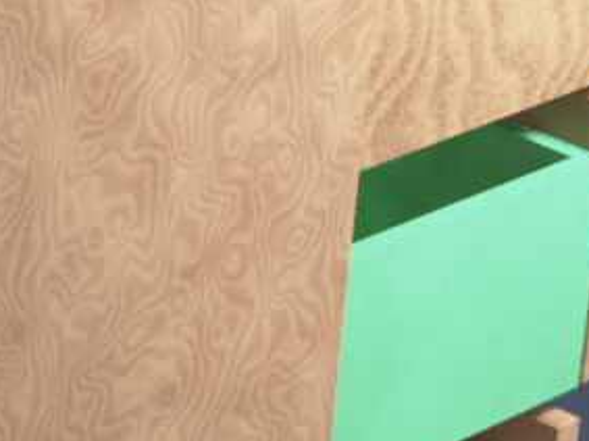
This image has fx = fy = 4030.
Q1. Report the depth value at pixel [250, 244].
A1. I'd estimate 118.7 centimetres.

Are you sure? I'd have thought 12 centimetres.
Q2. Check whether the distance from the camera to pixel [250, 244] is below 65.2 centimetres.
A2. no

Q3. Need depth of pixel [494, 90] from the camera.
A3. Pixel [494, 90] sits about 128.7 centimetres away.

